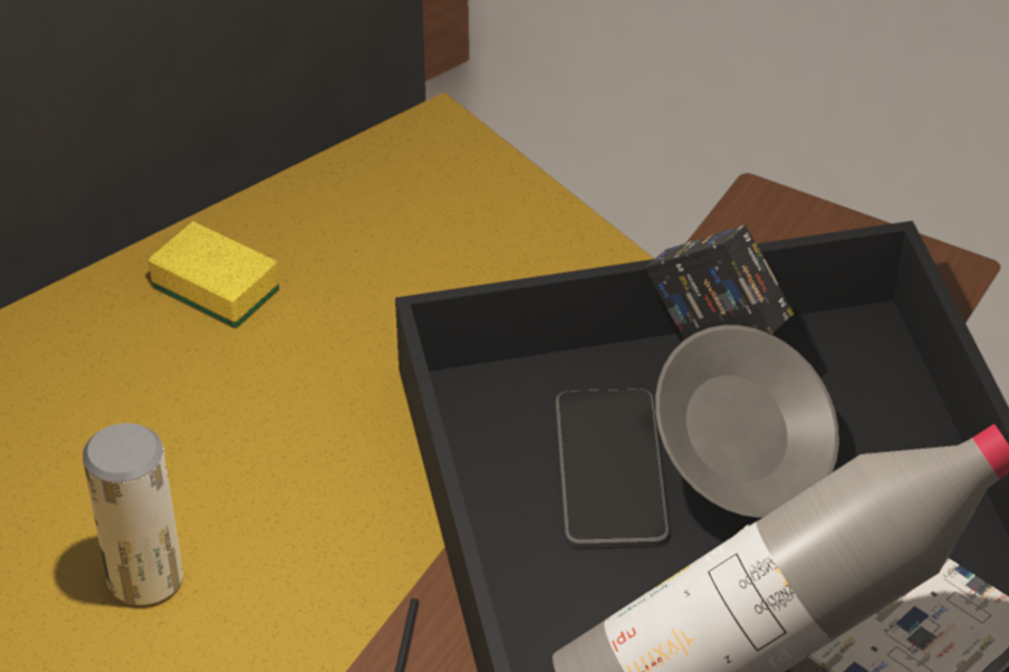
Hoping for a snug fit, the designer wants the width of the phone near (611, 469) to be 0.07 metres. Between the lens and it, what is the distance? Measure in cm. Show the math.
Actual size ~ 7.2 cm
Edge pixels: (560, 472), (659, 464)
Size in the image = sqrt((659 - 560)**2 + (472 - 464)**2) = 99 px
Focal length ~ 2300 px
Distance = focal length * actual size / size in the image = 2300 * 7.2 / 99 = 167.3 cm
